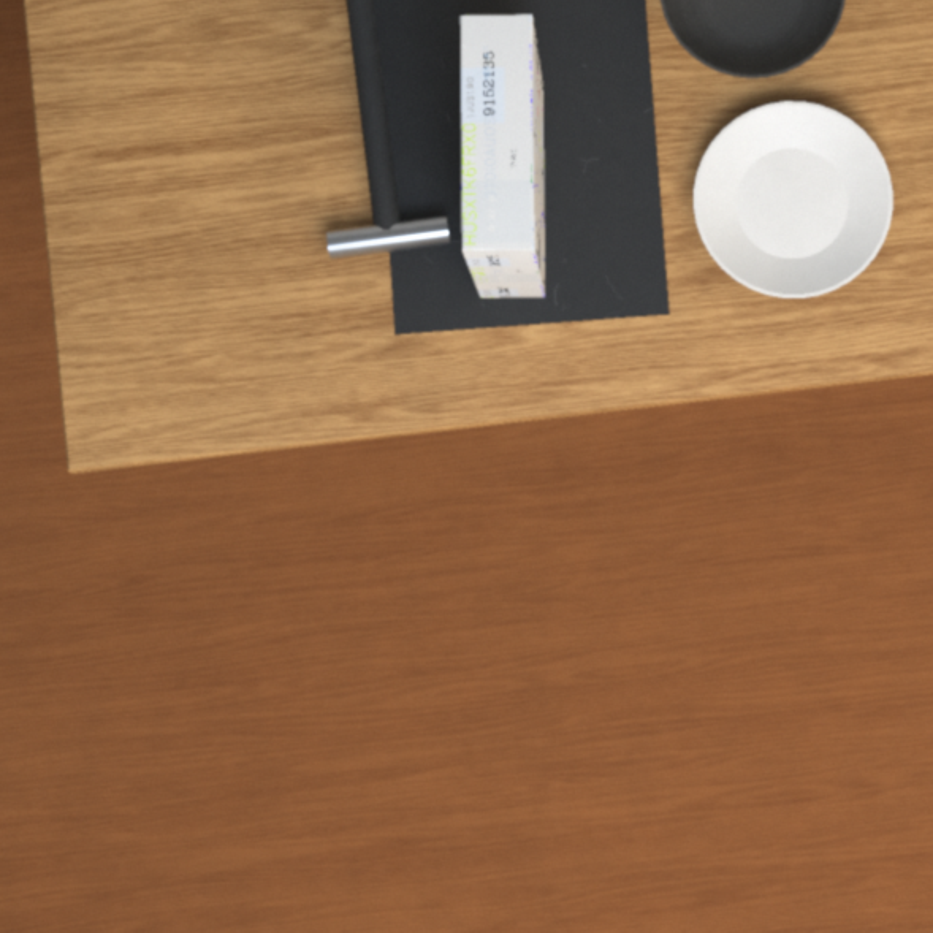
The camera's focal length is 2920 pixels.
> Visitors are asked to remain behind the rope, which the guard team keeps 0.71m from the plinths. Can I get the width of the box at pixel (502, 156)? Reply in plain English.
It's about 0.07m across.
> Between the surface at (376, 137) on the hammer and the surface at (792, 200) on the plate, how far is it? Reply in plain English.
~0.39m
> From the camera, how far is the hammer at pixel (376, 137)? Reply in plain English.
The camera is 2.66m from the hammer at pixel (376, 137).
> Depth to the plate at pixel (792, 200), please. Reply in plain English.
Maybe 2.68m.
